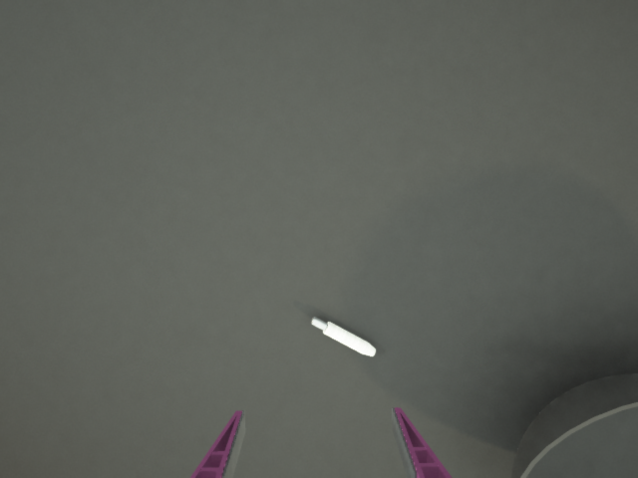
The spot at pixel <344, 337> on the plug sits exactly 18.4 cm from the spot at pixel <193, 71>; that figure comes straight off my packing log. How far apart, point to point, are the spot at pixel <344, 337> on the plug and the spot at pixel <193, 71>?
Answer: 18.4 cm.
